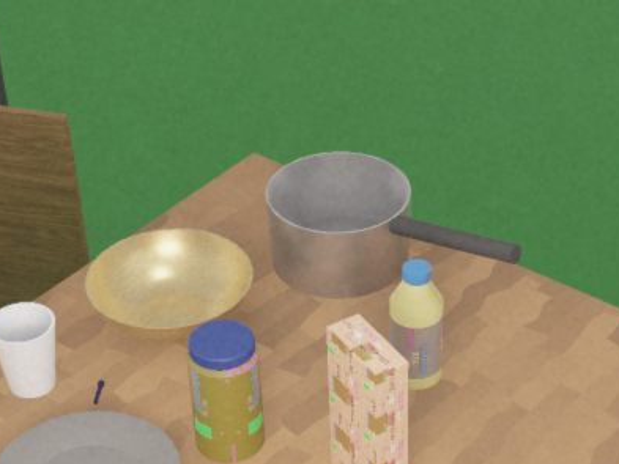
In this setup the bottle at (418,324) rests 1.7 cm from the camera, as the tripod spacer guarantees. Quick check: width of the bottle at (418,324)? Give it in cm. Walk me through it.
1.7 cm can't be right, so I'll go by the picture.
Distance ≈ 172.3 cm
Opposite edges: (389, 324), (441, 324)
Size in the image = 441 - 389 = 52 px
Focal length ≈ 1620 px
True size = distance · size in the image / focal length = 172.3 · 52 / 1620 = 5.5 cm
